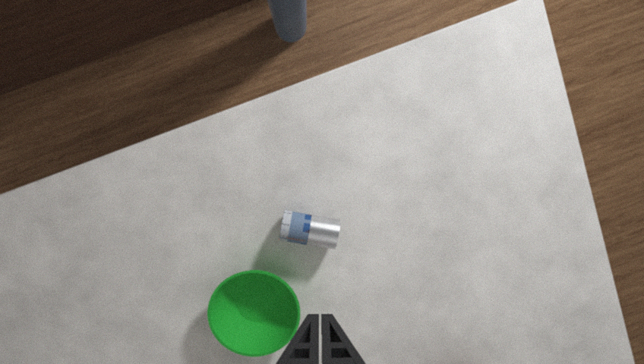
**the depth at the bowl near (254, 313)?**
382 mm

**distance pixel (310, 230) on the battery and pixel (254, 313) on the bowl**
128 mm

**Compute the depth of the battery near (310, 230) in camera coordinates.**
343 mm

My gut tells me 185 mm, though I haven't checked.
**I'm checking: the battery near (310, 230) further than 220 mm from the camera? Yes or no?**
yes

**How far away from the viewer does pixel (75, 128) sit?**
965 mm

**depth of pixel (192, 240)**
372 mm

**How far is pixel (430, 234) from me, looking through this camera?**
383 mm

